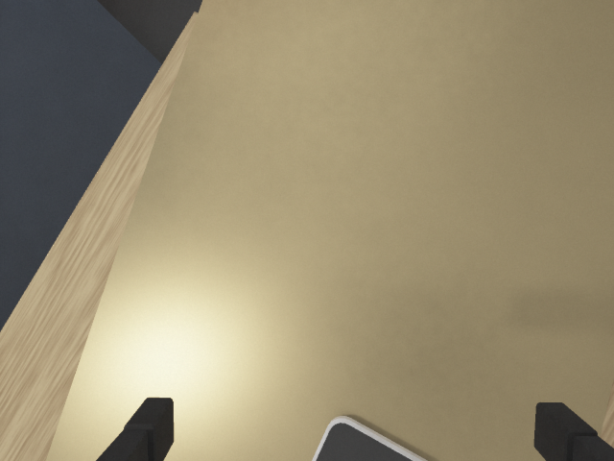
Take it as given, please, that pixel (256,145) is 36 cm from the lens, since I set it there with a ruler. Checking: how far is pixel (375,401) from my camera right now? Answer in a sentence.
The scene depth at pixel (375,401) is 31.3 cm.

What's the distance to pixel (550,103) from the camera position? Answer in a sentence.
Measured from the camera, pixel (550,103) is 31.9 cm away.

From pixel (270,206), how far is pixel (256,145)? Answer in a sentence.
Measured in 3D, the distance from pixel (270,206) to pixel (256,145) is 5.2 cm.

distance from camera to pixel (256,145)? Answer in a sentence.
Seen from the camera, pixel (256,145) lies at a depth of 36 cm.

